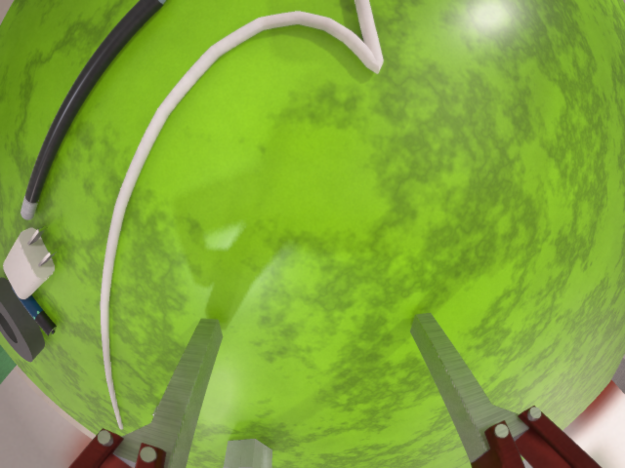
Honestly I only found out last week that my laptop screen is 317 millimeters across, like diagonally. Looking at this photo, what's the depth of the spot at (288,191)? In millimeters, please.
81
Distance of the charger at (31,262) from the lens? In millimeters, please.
70
